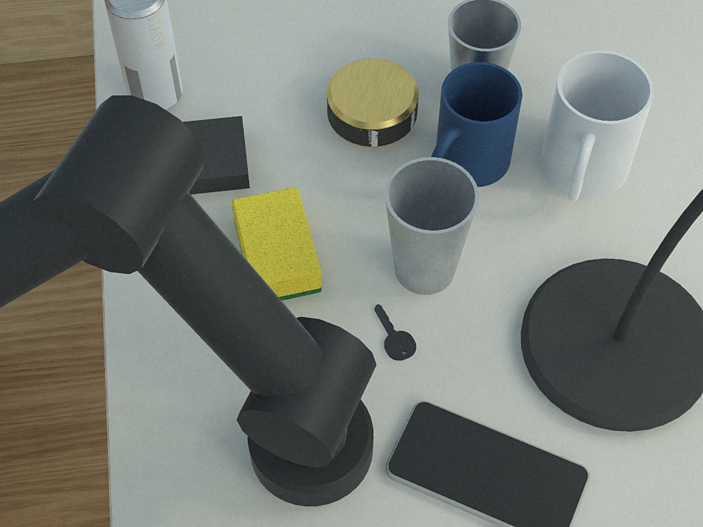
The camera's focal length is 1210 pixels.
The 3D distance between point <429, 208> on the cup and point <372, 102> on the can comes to 139 millimetres.
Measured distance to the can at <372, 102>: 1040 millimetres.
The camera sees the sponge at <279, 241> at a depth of 964 millimetres.
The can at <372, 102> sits 1040 millimetres from the camera.
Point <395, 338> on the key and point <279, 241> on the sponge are 120 millimetres apart.
